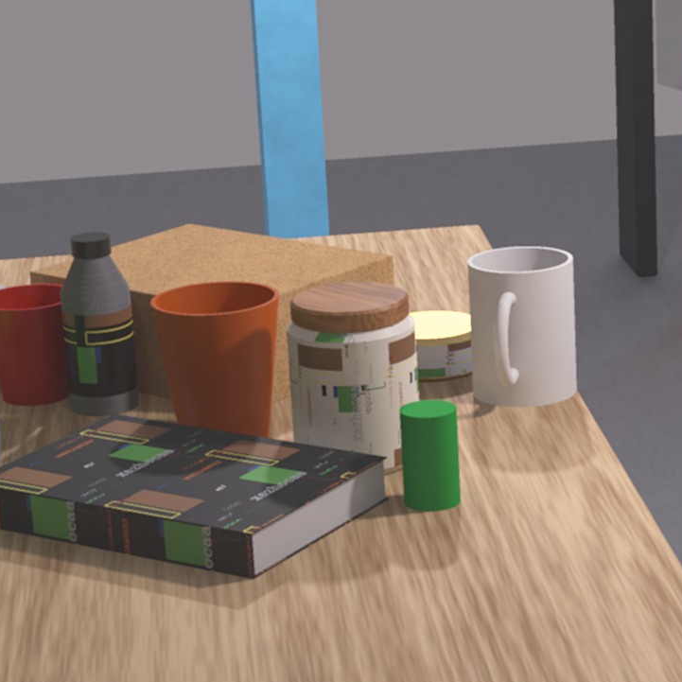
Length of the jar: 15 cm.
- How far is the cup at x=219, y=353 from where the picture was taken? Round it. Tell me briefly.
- The depth is 206 cm.
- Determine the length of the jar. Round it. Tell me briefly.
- Based on your figure, 15 cm.
